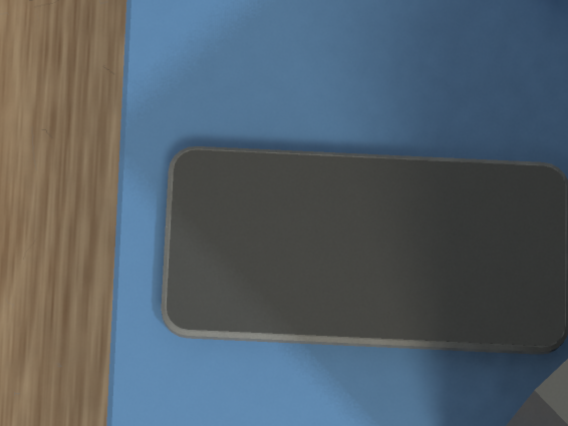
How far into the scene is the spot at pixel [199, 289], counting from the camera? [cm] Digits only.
85.6

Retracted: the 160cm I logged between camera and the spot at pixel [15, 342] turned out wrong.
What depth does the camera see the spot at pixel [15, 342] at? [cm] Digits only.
150.4

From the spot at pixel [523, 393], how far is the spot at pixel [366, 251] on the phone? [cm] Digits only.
8

